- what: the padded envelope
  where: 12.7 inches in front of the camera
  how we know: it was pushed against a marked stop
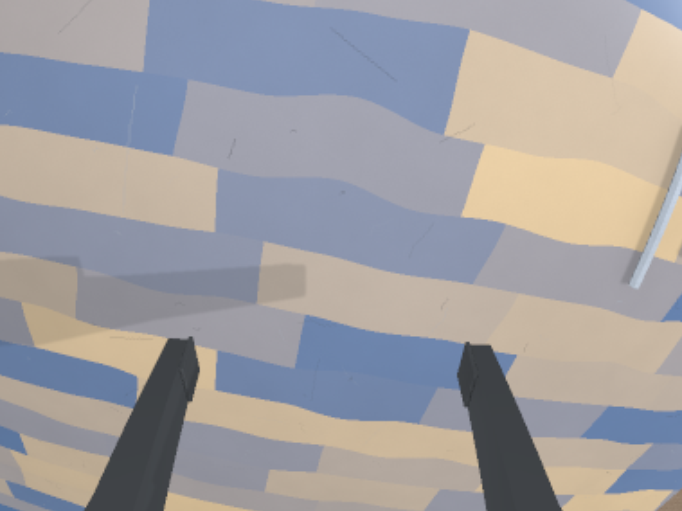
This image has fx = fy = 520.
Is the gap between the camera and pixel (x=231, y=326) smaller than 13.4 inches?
yes
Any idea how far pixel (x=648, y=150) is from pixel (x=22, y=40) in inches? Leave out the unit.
9.5
